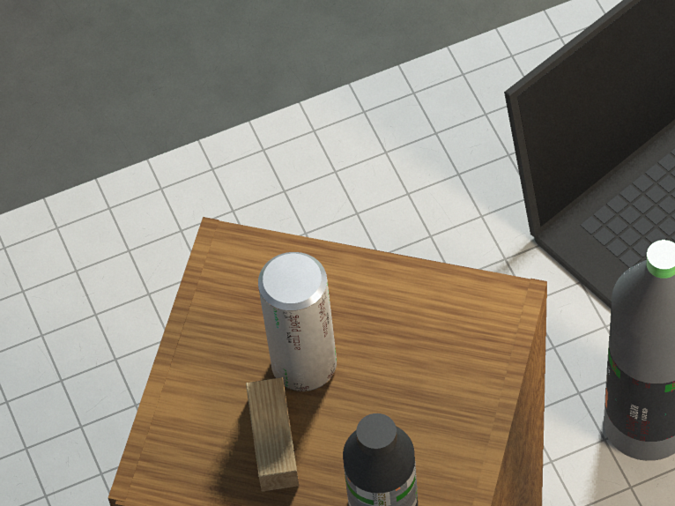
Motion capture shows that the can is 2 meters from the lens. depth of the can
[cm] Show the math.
Depth = 200.0 cm (given)
Answer: 200.0 cm
